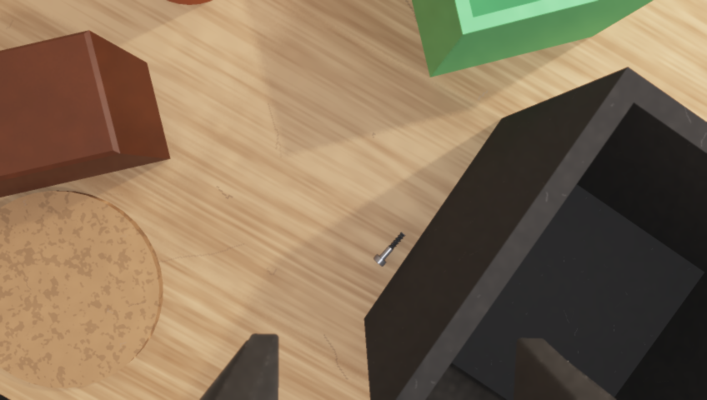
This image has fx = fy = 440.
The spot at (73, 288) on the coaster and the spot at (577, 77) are 23.9 centimetres apart.
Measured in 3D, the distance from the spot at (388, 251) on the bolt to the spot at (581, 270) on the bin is 8.6 centimetres.
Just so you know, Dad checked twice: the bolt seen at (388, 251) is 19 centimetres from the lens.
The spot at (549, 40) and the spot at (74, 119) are 17.8 centimetres apart.
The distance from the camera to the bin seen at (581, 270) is 19.2 centimetres.
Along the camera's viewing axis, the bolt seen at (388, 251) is 19 centimetres out.
